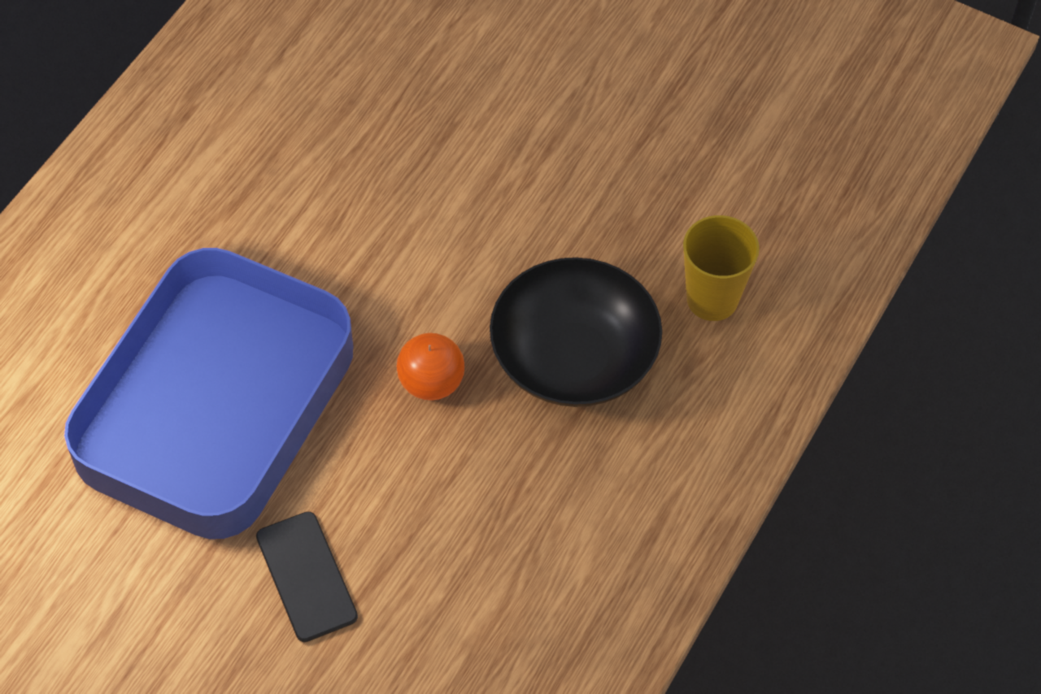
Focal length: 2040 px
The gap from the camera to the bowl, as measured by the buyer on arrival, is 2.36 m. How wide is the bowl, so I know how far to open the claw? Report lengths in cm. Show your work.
Distance = 236.0 cm (your figure)
Endpoints: (490, 332), (661, 332)
Span in pixels = 661 - 490 = 171 px
Actual span = distance · span in pixels / focal length = 236.0 · 171 / 2040 = 19.8 cm
